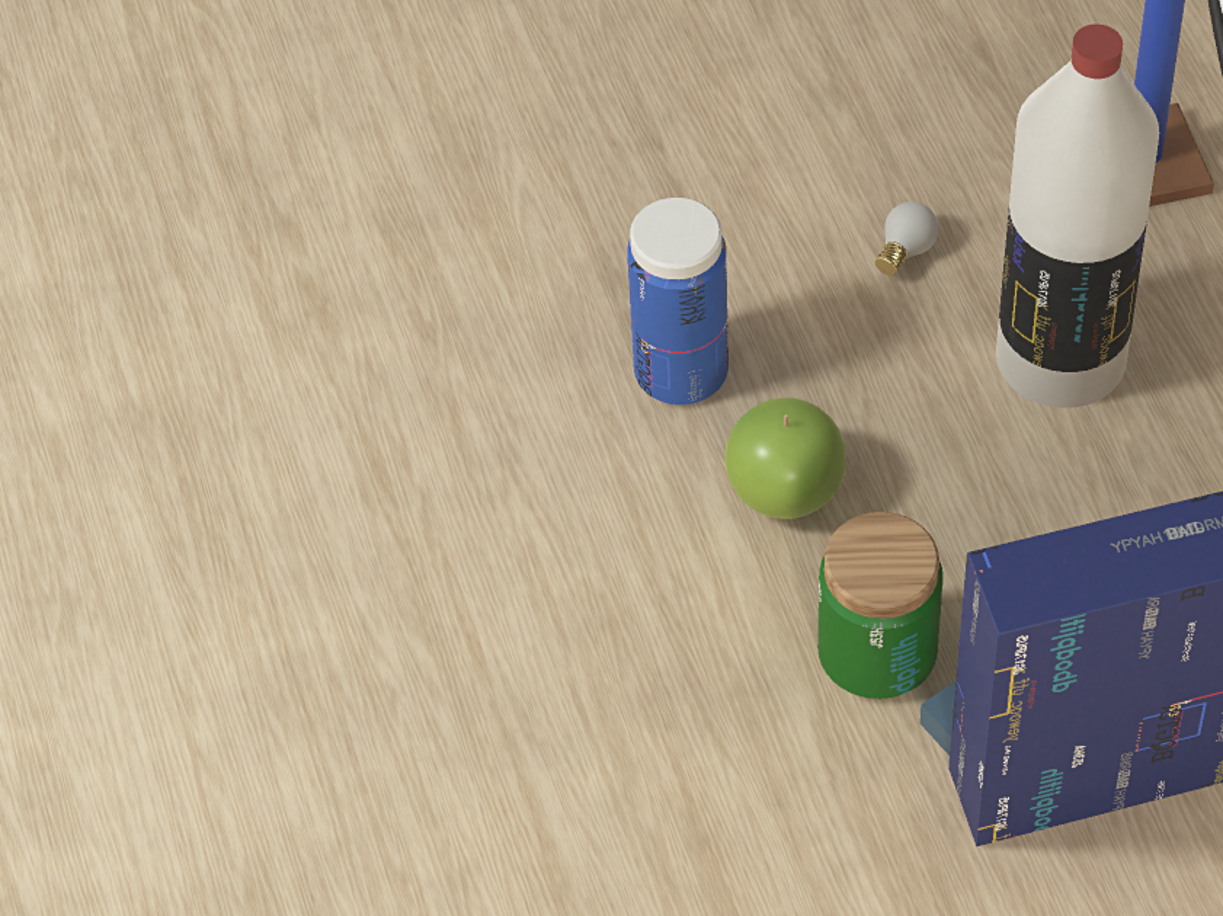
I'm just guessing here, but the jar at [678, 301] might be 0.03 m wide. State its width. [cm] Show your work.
Distance from the camera ≈ 205.0 cm
Edges: (629, 301), (725, 300)
Size in pixels = sqrt((725 - 629)^2 + (301 - 300)^2) = 96 px
Focal length ≈ 3220 px
True size = distance from the camera * size in pixels / focal length = 205.0 * 96 / 3220 = 6.1 cm
